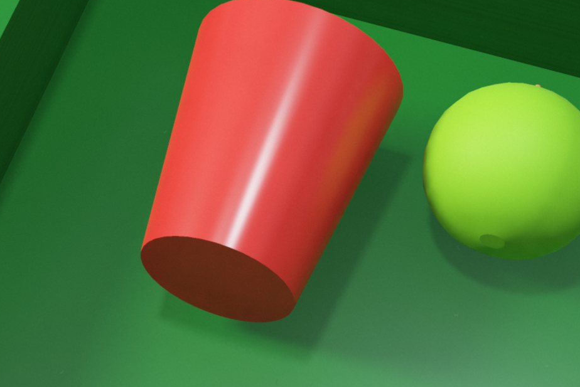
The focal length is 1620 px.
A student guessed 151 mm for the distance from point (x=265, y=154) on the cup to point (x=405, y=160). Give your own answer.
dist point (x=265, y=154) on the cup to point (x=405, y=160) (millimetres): 112
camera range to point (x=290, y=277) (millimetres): 623
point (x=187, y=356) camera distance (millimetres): 671
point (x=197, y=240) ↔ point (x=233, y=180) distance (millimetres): 27
